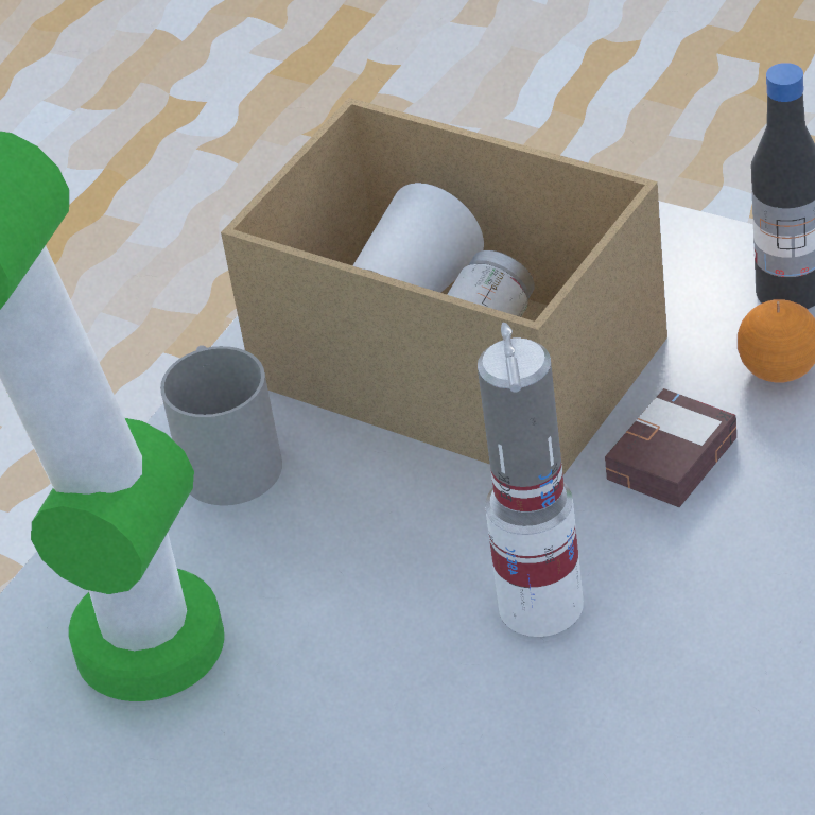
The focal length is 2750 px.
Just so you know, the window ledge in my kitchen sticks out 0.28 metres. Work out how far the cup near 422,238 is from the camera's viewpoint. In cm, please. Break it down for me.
Real span ≈ 8.1 cm
Opposite edges: (382, 218), (464, 267)
Span in pixels = √((464 − 382)² + (267 − 218)²) = 96 px
Depth = focal length × real span / span in pixels = 2750 × 8.1 / 96 = 232.0 cm
